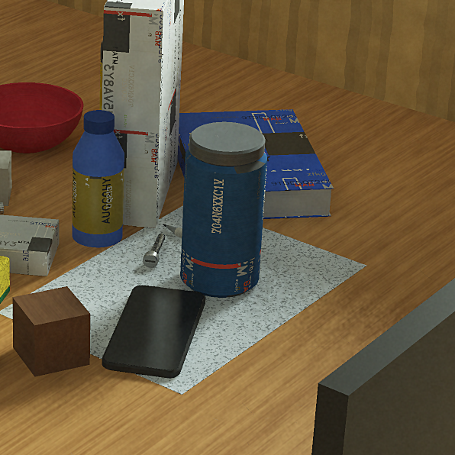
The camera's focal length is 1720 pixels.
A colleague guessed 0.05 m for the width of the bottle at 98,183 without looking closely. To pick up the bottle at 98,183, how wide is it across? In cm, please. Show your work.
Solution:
Distance from the camera ≈ 168.9 cm
Edge pixels: (72, 178), (123, 178)
Apparent size = 123 - 72 = 51 px
Actual size = distance from the camera · apparent size / focal length = 168.9 · 51 / 1720 = 5.0 cm
